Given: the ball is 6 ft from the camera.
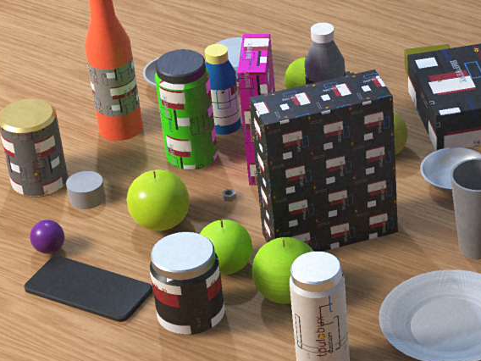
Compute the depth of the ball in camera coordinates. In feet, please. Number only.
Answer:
6
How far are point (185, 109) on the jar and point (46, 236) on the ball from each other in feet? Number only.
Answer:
0.7
